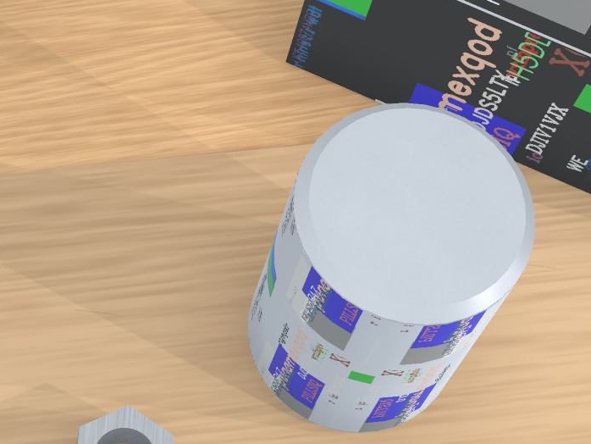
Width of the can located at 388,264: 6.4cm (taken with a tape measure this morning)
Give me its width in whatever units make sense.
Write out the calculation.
True size = 6.4 cm (given)
No estimate is needed, so the answer is 6.4 cm.
